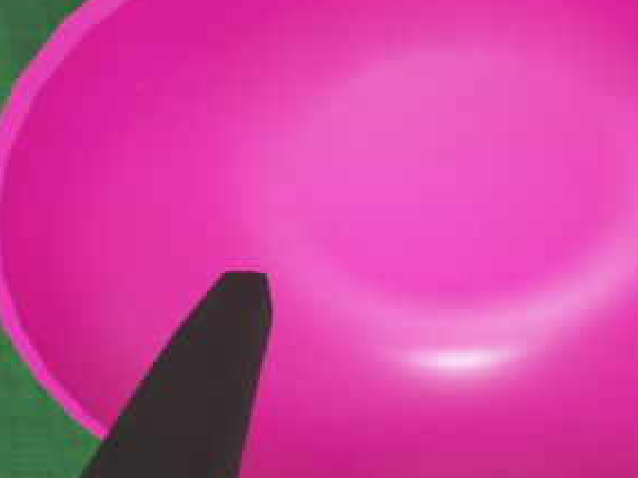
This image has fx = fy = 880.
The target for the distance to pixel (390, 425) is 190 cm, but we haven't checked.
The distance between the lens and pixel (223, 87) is 17 cm.
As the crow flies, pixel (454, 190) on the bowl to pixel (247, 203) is 4 cm.
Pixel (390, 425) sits 22 cm from the camera.
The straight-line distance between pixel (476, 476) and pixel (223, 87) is 11 cm.
